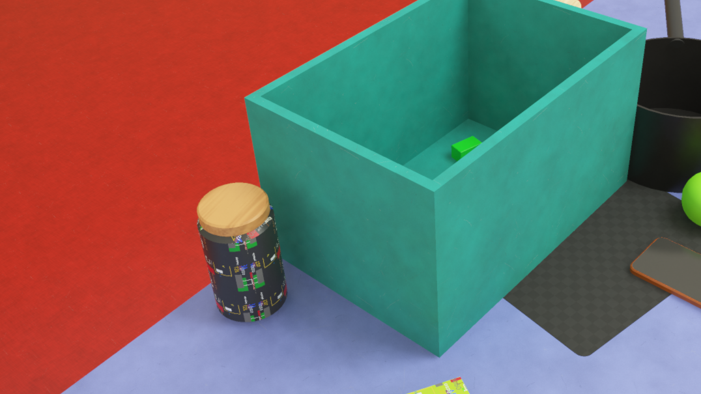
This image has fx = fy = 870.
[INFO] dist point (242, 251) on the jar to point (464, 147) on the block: 38.4 centimeters
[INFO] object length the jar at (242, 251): 15.3 centimeters
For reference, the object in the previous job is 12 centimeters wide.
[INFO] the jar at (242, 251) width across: 7.7 centimeters
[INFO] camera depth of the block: 116.5 centimeters
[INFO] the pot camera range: 122.2 centimeters
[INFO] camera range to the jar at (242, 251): 89.6 centimeters
